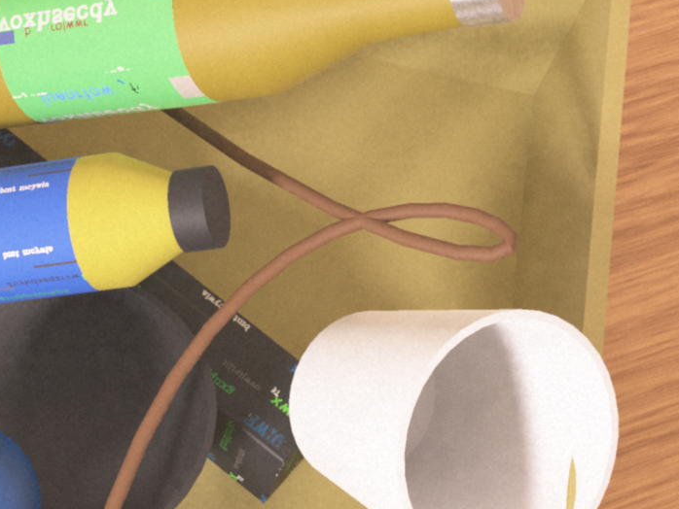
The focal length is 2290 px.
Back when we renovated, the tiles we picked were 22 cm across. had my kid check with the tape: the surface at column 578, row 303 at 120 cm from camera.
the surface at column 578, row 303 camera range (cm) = 120
